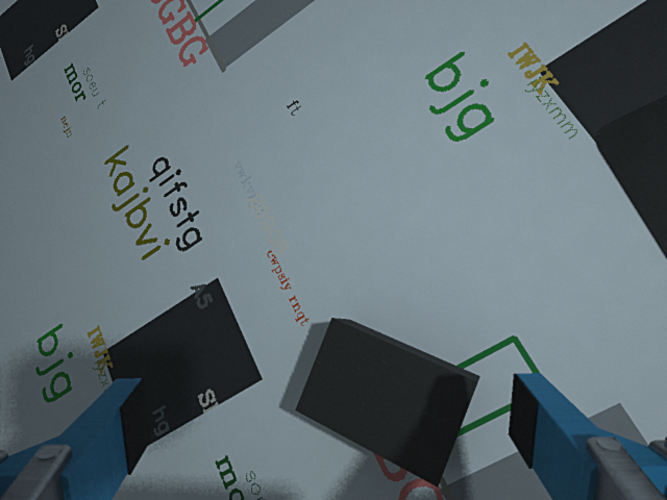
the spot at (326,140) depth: 25 centimeters
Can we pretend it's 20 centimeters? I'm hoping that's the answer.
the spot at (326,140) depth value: 25 centimeters
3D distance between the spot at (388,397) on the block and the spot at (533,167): 12 centimeters
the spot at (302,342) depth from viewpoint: 23 centimeters
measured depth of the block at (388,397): 19 centimeters
